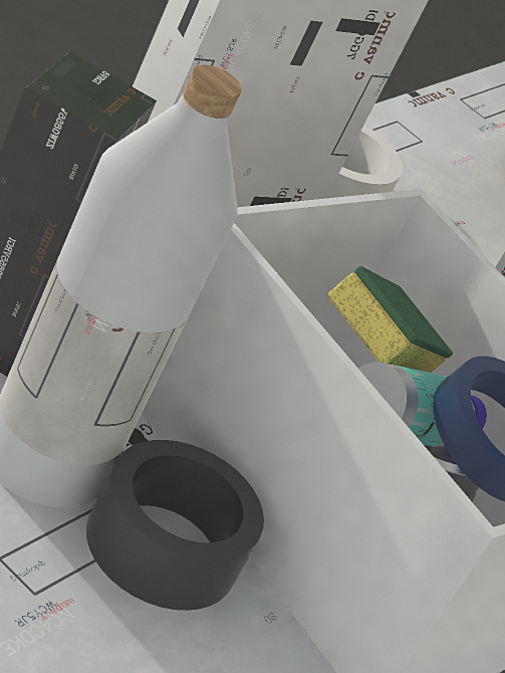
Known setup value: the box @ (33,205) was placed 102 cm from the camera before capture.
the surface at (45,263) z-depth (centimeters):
104
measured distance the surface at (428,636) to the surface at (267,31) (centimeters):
41
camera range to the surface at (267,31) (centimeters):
115
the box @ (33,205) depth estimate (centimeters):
102
